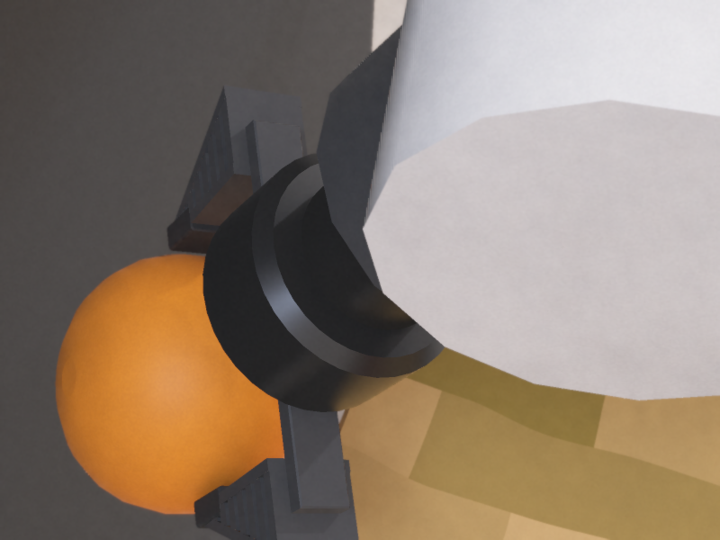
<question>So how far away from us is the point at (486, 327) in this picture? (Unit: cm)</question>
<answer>~33.8 centimeters</answer>
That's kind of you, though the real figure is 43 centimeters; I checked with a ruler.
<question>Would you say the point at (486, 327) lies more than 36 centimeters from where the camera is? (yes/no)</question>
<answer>Yes</answer>
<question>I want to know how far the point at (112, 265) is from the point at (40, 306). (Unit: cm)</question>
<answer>~9.9 centimeters</answer>
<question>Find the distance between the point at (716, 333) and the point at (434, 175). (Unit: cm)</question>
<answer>~9 centimeters</answer>
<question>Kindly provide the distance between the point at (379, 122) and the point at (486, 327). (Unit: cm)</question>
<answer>~6.6 centimeters</answer>
